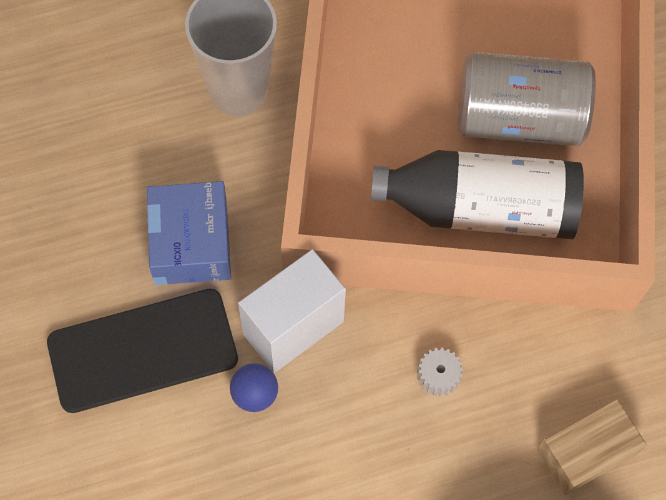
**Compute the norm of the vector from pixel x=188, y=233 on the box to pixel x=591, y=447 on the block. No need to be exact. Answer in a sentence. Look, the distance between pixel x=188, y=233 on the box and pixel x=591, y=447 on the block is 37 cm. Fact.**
Pixel x=188, y=233 on the box and pixel x=591, y=447 on the block are 37 cm apart.

